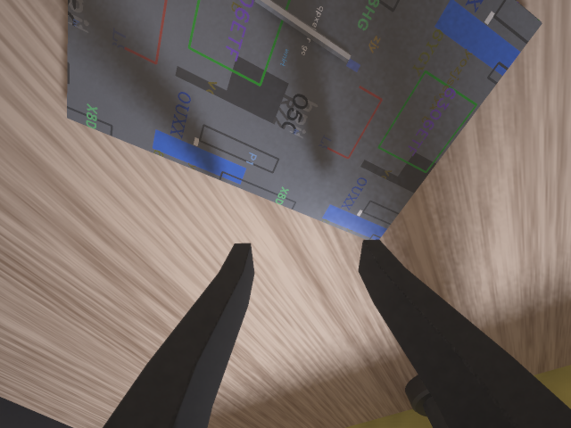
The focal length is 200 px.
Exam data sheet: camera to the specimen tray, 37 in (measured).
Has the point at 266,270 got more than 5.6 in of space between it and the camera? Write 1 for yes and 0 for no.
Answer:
1
